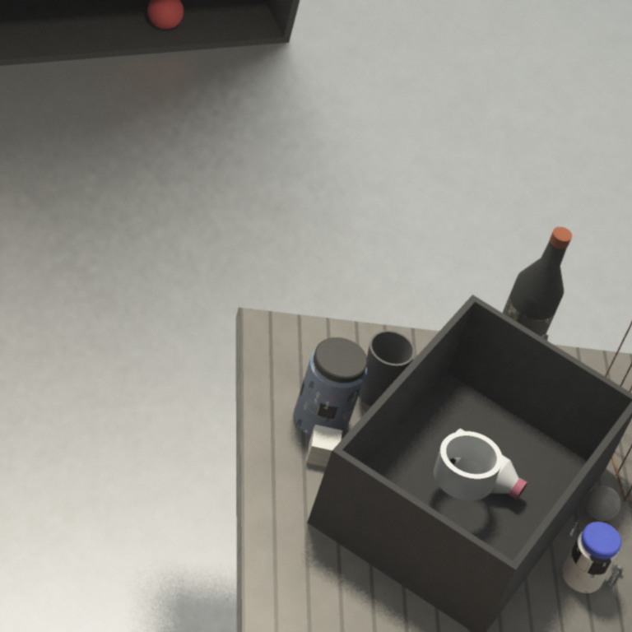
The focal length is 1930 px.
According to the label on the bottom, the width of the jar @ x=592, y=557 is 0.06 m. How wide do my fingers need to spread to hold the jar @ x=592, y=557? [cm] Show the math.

Physical span: about 6.0 cm (as stated)
No estimate is needed, so the answer is 6.0 cm.
